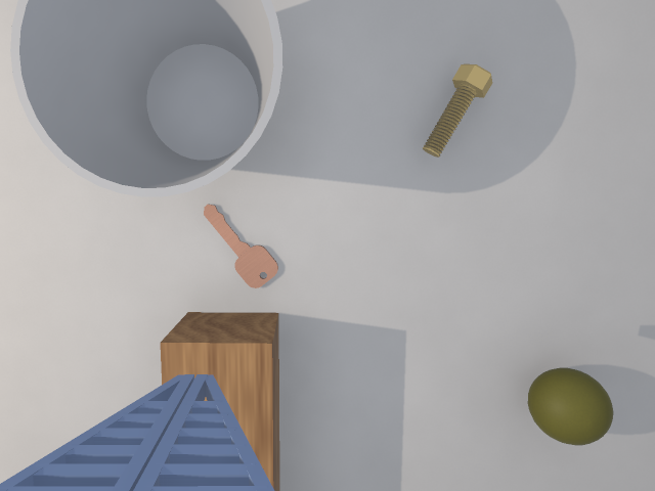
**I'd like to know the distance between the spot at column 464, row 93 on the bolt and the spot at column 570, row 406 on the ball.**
I'd say 6.2 inches.

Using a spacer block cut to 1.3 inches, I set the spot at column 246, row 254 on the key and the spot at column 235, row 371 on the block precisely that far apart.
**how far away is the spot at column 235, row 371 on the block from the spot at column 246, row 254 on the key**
It's 1.3 inches.

